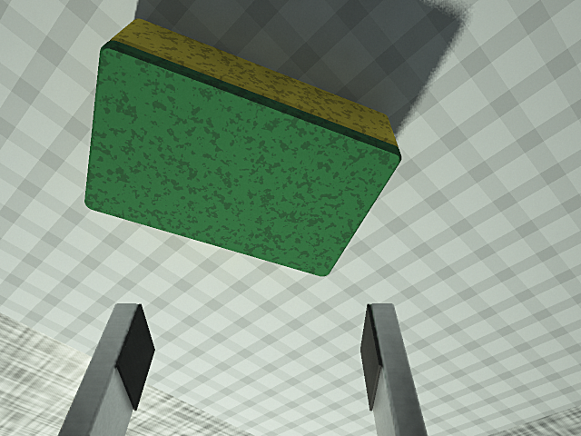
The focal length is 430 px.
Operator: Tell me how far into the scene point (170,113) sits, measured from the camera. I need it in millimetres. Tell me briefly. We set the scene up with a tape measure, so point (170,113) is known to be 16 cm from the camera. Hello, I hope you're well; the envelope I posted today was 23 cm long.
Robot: The distance between the lens and point (170,113) is 160 mm.
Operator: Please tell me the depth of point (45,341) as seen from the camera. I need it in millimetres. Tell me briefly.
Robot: The range from the camera to point (45,341) is 316 mm.
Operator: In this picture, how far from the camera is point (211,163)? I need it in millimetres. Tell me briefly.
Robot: In camera coordinates, point (211,163) has a depth of 173 mm.
